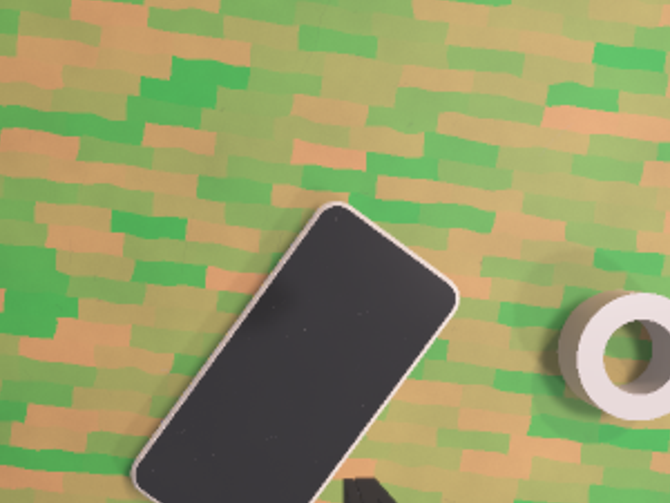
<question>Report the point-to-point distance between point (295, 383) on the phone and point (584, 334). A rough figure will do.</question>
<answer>12 centimetres.</answer>
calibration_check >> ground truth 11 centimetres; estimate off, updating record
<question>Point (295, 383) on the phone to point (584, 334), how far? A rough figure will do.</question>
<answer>11 centimetres.</answer>
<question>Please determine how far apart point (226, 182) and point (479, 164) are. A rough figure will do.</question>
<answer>10 centimetres.</answer>
